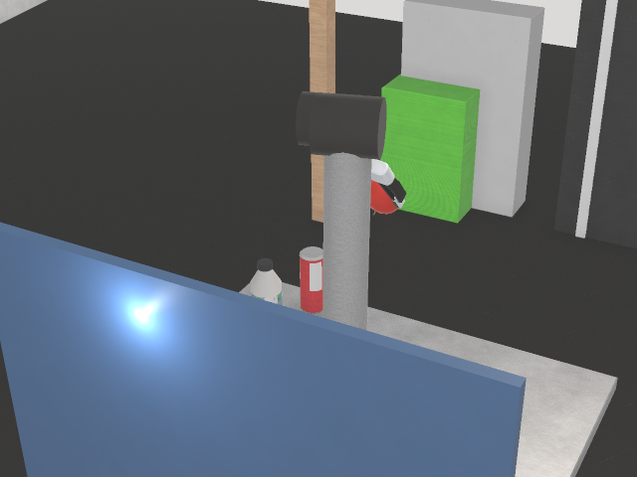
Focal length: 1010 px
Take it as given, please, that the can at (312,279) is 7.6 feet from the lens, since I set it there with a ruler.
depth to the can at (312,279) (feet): 7.6
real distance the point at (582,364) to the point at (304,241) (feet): 4.7
